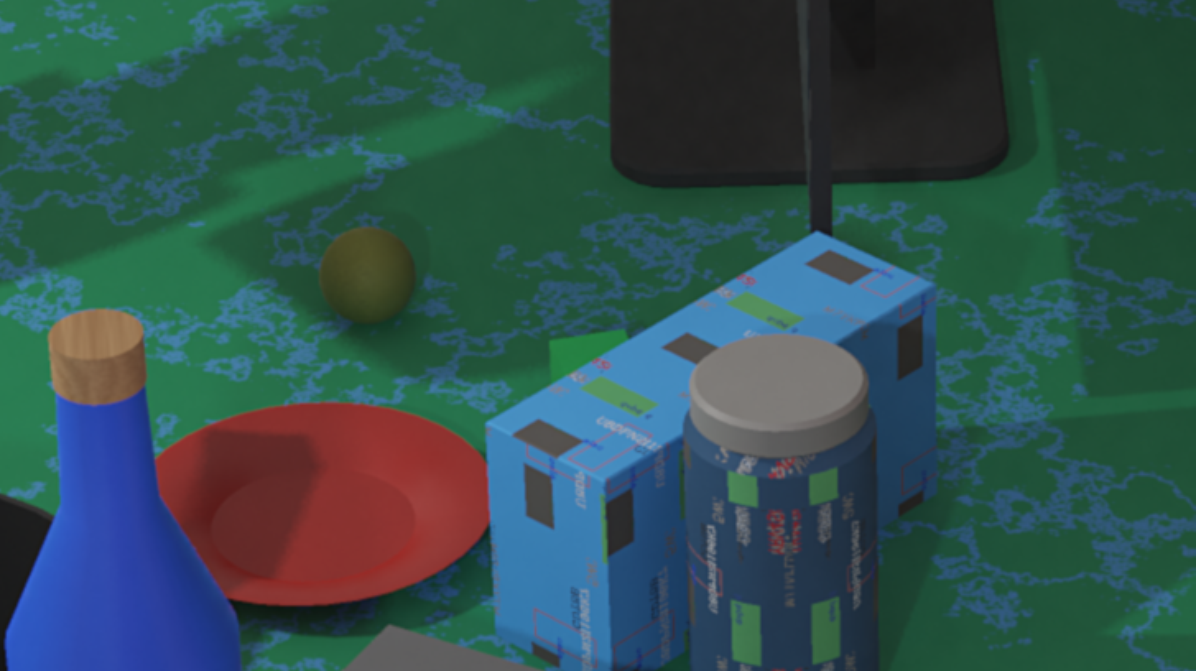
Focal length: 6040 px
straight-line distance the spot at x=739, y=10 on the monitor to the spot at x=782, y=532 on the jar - 1.8 ft.
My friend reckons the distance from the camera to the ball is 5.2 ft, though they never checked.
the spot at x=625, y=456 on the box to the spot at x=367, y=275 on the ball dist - 0.9 ft.
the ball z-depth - 8.1 ft.
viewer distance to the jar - 7.1 ft.
